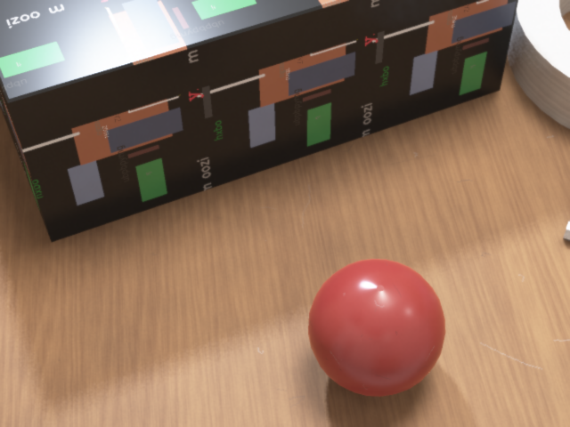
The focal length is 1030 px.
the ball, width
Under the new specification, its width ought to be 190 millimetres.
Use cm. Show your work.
Distance: about 31.6 cm
Endpoints: (308, 327), (444, 327)
Span in the image = 444 - 308 = 136 px
True span = distance * span in the image / focal length = 31.6 * 136 / 1030 = 4.2 cm
